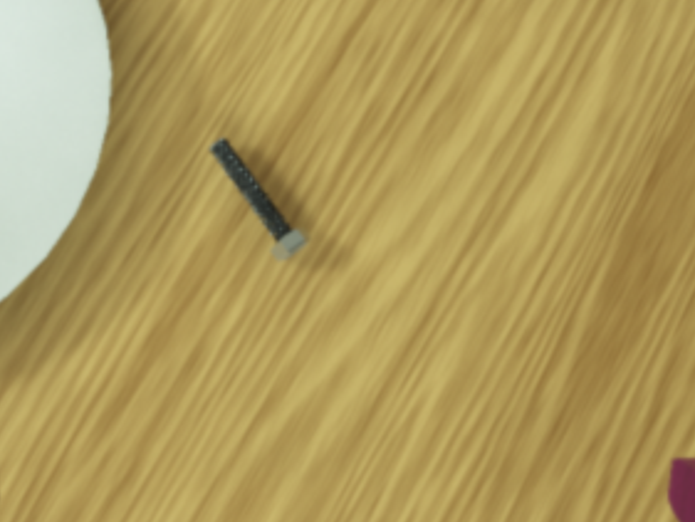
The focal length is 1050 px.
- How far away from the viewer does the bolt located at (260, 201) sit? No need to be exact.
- Approximately 27 cm.
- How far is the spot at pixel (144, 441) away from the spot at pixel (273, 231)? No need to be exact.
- About 6 cm apart.
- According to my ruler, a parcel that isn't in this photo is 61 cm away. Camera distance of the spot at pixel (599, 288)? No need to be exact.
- 29 cm.
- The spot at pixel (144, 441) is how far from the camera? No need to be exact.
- 26 cm, roughly.
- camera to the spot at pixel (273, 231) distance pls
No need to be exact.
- I'd say 27 cm.
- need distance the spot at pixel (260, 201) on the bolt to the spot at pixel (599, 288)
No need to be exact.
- Straight line: 9 cm.
